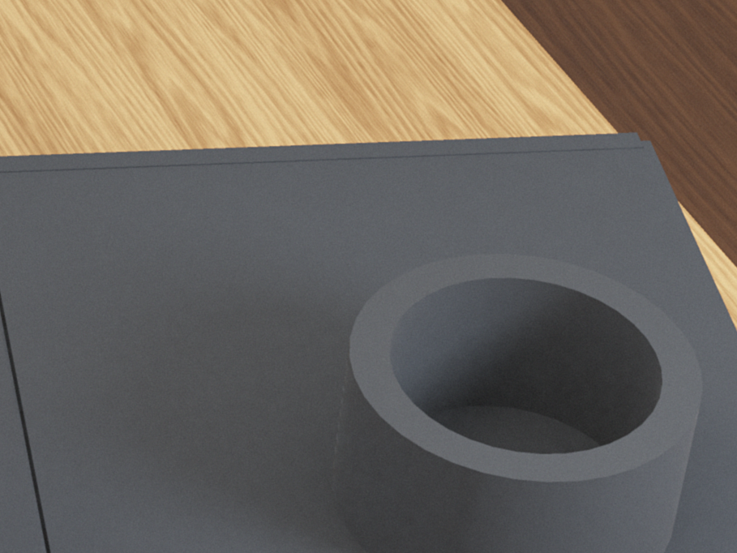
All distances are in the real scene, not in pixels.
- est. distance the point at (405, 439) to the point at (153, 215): 17.5 centimeters
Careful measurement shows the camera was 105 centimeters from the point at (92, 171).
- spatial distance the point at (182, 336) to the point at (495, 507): 14.2 centimeters
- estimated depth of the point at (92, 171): 105 centimeters
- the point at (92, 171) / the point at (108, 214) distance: 2.3 centimeters
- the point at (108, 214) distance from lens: 103.3 centimeters
